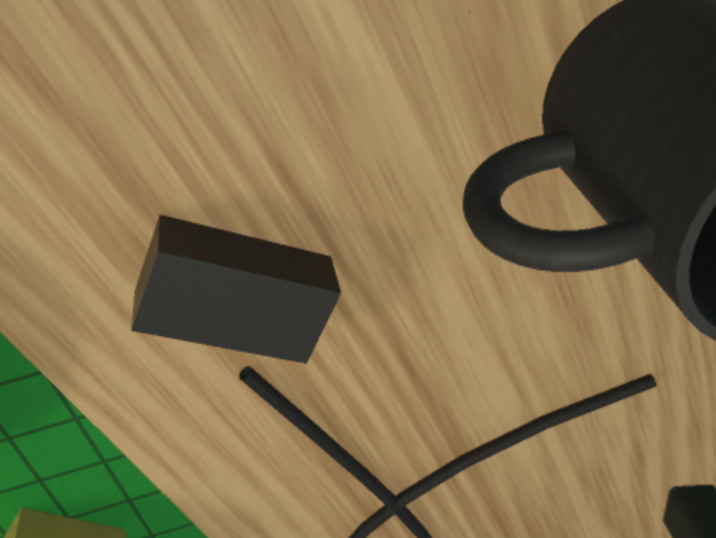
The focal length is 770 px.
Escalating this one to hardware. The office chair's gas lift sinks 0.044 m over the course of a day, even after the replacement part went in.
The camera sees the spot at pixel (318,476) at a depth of 0.306 m.
